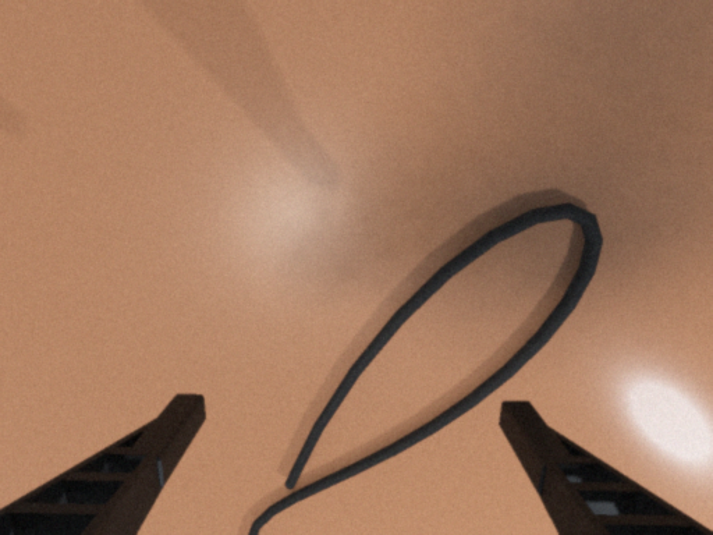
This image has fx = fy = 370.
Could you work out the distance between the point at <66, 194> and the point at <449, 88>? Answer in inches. 6.5
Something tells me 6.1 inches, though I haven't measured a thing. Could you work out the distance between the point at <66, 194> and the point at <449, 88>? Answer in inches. 6.5
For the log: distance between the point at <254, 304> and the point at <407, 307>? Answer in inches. 2.7
